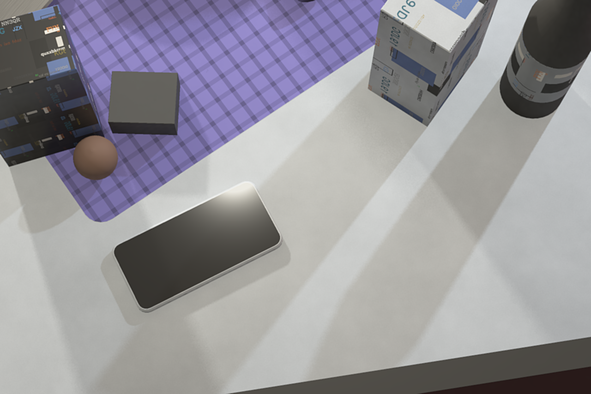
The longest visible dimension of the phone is 14.1 cm.
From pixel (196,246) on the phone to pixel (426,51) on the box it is 26.8 cm.
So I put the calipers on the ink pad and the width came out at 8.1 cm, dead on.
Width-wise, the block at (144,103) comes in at 6.2 cm.
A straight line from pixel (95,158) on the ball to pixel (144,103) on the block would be 6.9 cm long.
